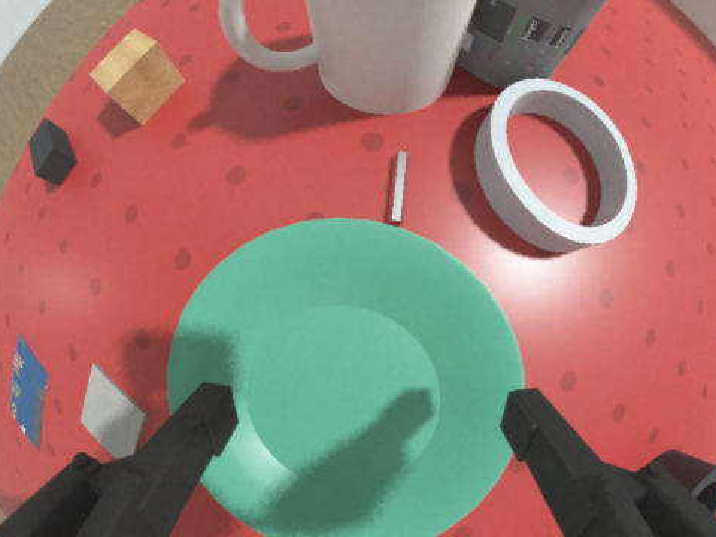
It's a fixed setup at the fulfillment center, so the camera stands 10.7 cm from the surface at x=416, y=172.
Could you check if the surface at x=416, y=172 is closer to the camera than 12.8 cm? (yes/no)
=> Yes.
